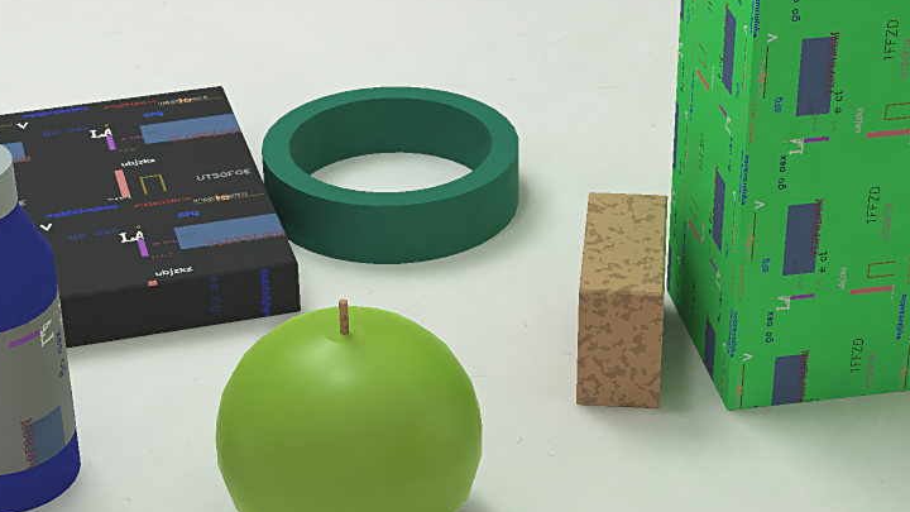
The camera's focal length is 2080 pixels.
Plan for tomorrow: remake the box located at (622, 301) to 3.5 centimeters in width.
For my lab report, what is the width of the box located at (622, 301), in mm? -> 26 mm
